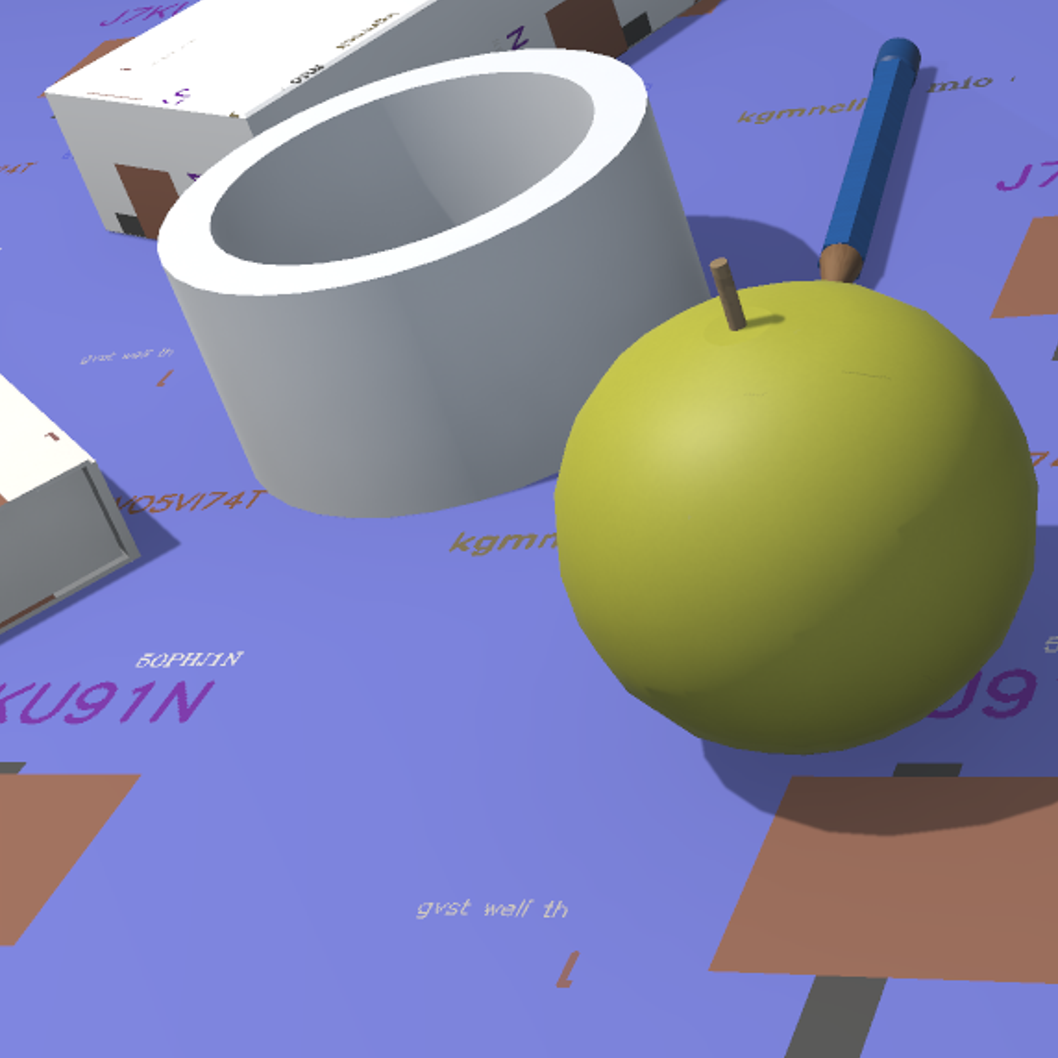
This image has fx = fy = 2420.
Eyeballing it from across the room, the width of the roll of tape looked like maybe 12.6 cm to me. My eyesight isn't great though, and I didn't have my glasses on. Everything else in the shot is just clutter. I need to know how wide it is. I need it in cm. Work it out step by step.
Distance from the camera: about 45.0 cm
Opposite edges: (205, 365), (681, 207)
Size in pixels = sqrt((681 - 205)^2 + (365 - 207)^2) = 502 px
Physical size = distance from the camera * size in pixels / focal length = 45.0 * 502 / 2420 = 9.3 cm
